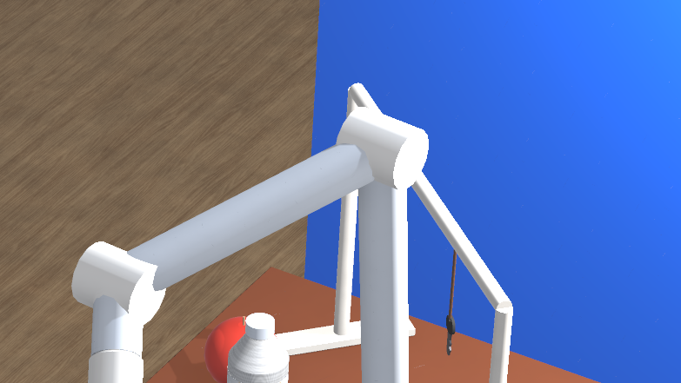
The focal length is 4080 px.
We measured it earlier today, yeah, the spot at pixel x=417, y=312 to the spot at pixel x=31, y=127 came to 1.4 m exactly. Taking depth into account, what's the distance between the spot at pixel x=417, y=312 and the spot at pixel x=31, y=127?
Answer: 1.4 m
